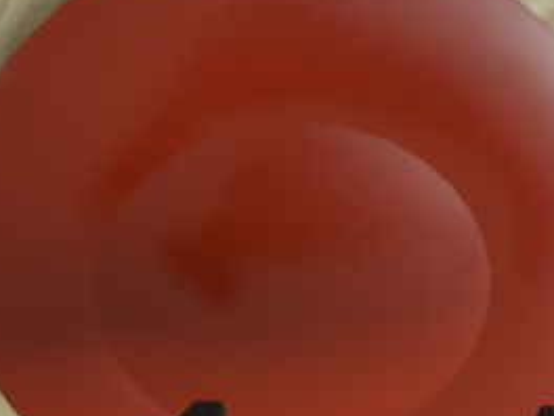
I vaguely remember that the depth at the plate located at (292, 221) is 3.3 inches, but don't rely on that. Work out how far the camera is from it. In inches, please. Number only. 5.4
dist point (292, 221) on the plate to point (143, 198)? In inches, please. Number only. 1.7
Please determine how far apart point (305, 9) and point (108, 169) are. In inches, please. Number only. 2.5
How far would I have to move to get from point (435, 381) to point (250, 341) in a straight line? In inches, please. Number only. 2.8
